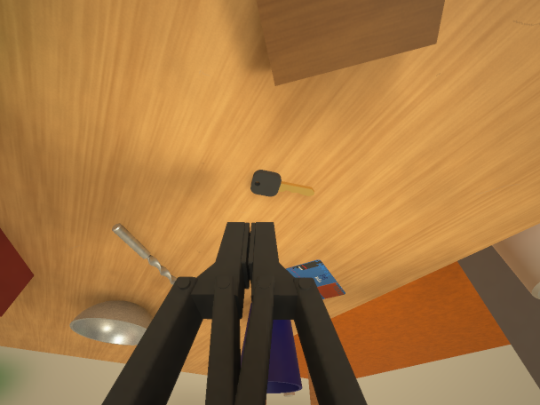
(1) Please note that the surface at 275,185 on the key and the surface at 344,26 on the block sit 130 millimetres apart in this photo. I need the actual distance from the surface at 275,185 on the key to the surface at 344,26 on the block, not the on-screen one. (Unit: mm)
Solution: 130
